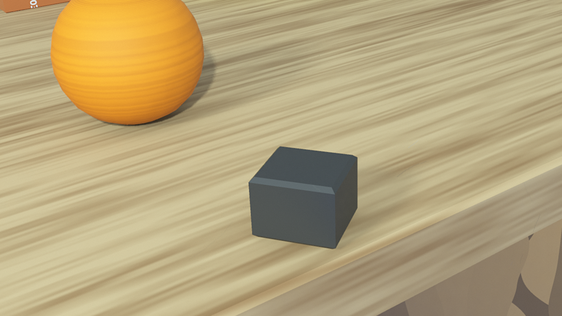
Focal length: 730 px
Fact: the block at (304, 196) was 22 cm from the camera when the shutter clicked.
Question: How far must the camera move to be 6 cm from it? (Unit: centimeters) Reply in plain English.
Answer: It works out to 16 cm.

